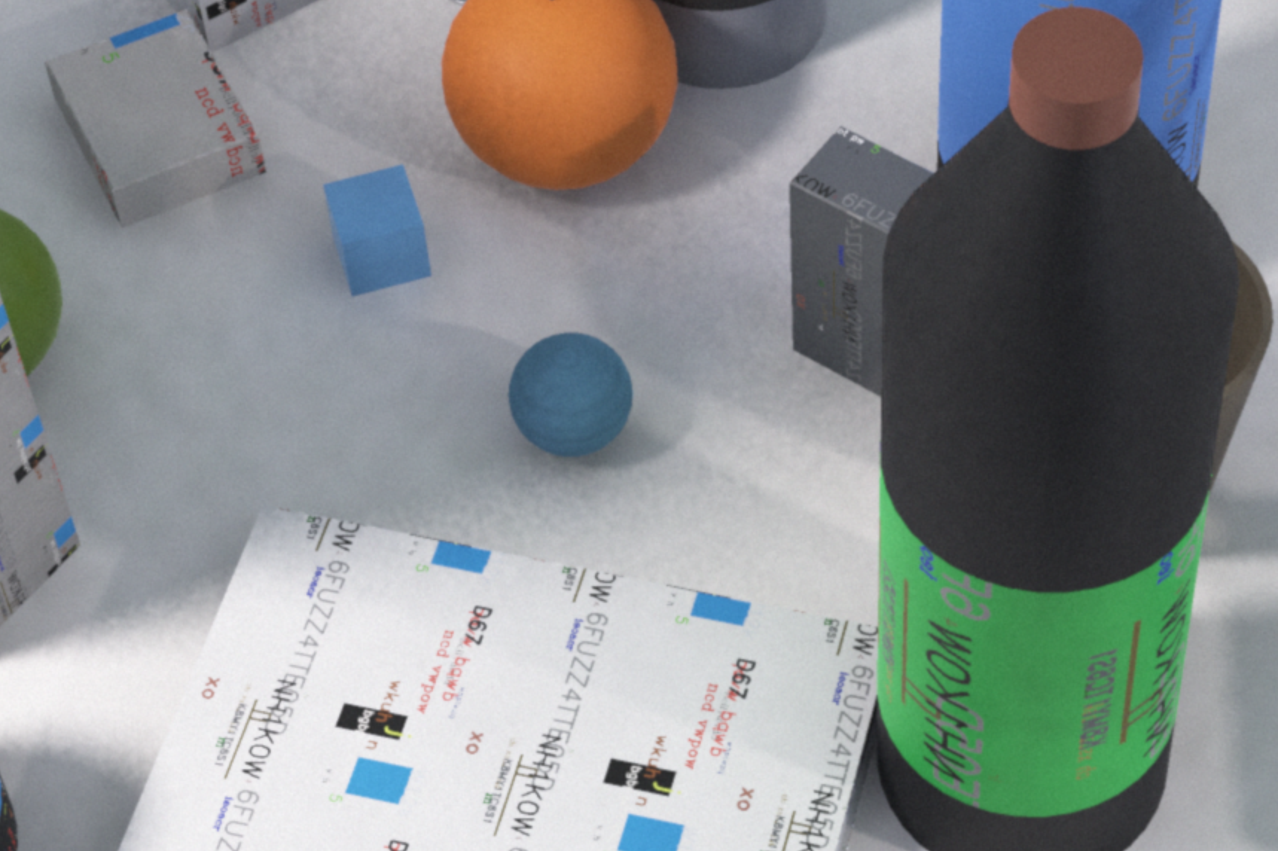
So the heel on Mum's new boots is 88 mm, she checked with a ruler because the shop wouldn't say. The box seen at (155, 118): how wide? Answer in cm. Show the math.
Depth ≈ 113.3 cm
Opposite edges: (80, 146), (229, 88)
Size in pixels = √((229 - 80)² + (146 - 88)²) = 160 px
Focal length ≈ 3300 px
Actual size = depth × size in pixels / focal length = 113.3 × 160 / 3300 = 5.5 cm
